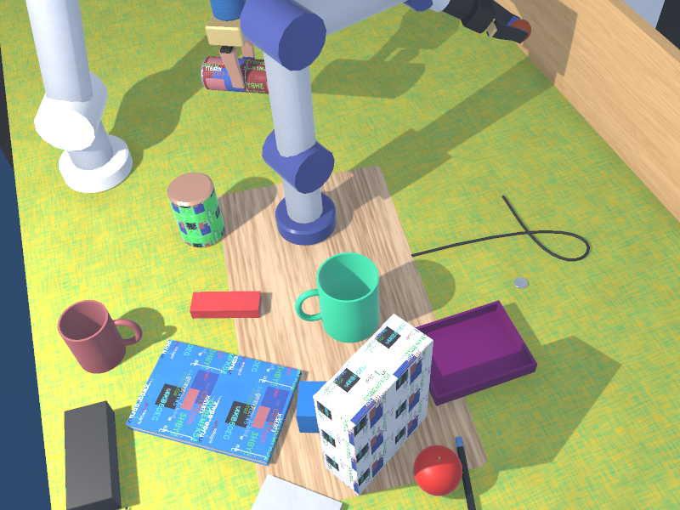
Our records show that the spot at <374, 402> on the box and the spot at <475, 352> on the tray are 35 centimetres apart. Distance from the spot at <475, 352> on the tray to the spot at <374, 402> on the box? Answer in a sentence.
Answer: Measured point to point, the spot at <374, 402> on the box and the spot at <475, 352> on the tray are 35 centimetres apart.
